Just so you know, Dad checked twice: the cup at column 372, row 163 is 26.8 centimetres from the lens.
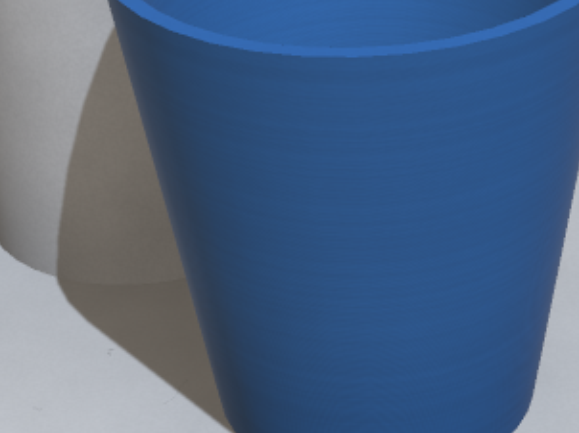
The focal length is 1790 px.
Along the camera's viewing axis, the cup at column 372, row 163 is 26.8 centimetres out.
